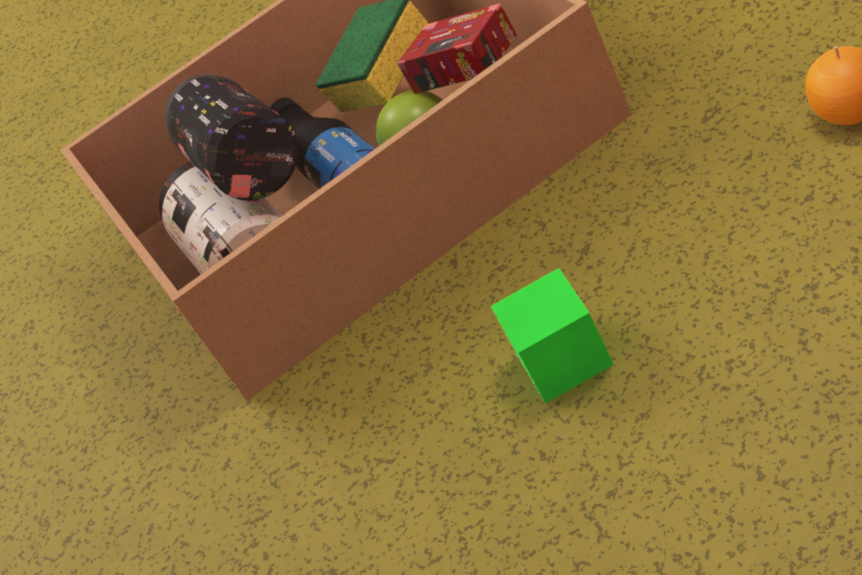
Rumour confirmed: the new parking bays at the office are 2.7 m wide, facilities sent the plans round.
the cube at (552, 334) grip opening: 0.057 m.
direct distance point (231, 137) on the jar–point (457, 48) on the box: 0.2 m.
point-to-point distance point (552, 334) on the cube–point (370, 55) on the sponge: 0.372 m.
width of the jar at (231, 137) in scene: 0.074 m.
